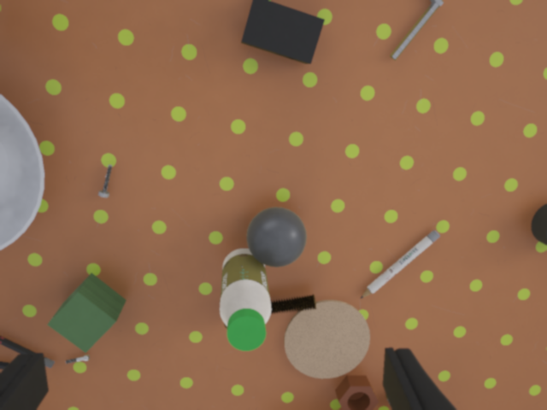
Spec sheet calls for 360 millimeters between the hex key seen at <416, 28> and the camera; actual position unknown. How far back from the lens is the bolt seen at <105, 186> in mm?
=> about 465 millimeters
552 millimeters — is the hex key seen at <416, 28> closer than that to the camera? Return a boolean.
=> true
